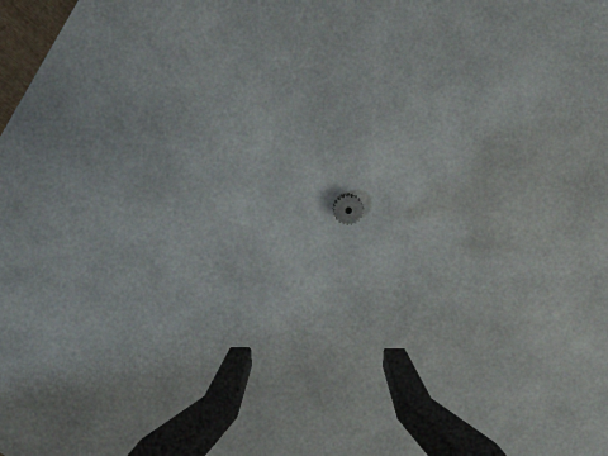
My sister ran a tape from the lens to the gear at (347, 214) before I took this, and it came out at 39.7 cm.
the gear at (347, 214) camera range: 39.7 cm
